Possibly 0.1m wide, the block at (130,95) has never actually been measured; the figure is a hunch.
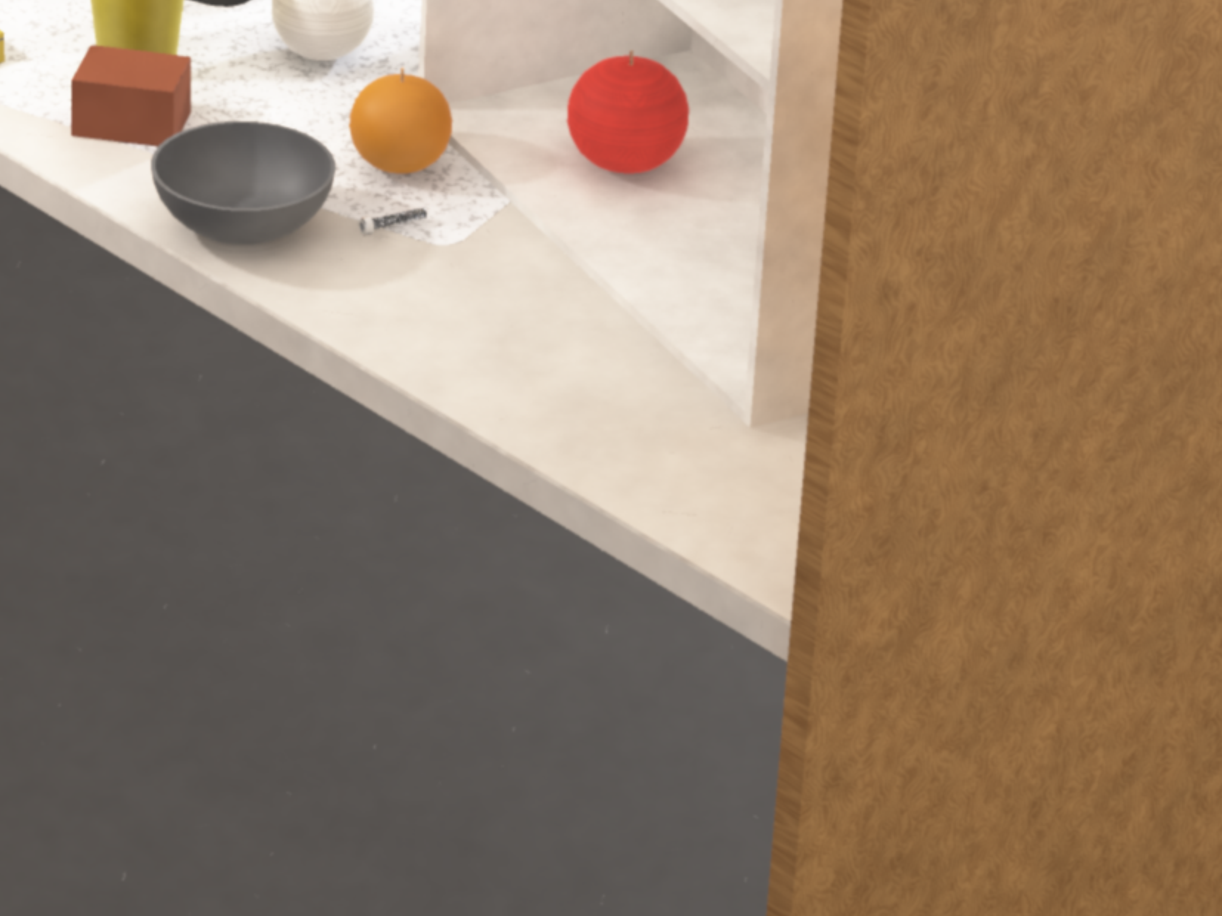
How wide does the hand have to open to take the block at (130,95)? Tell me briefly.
The block at (130,95) measures 0.08m across.
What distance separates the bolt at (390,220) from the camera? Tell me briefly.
Along the camera's viewing axis, the bolt at (390,220) is 3.33m out.
